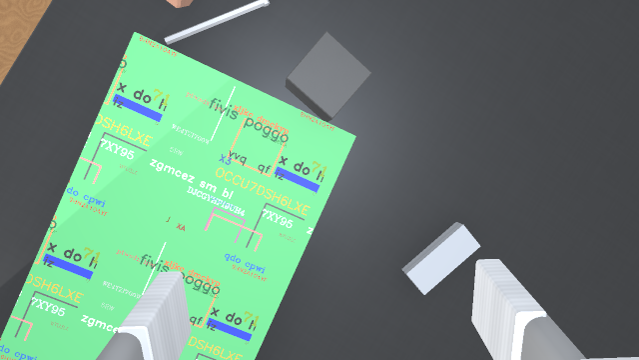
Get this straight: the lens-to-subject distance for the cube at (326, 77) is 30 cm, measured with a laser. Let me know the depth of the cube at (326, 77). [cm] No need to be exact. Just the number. 30
